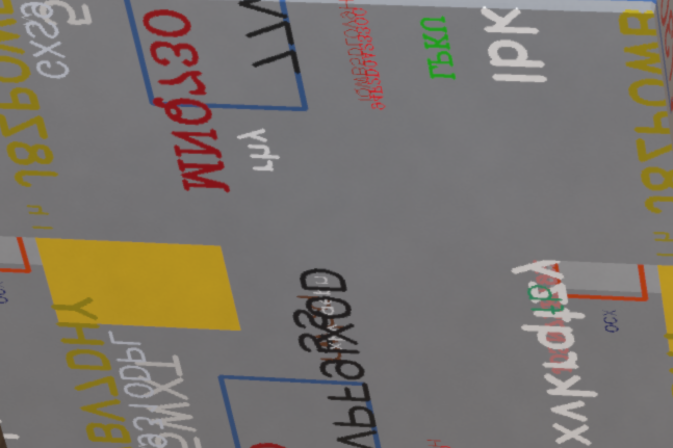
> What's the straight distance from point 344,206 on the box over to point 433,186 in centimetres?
2.2 cm
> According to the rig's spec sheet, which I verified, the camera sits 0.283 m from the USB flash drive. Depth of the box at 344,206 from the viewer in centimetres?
102.4 cm
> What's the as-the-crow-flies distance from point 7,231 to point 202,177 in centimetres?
5.3 cm
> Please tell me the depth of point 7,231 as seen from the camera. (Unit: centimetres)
105.2 cm
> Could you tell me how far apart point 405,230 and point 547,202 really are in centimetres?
3.5 cm
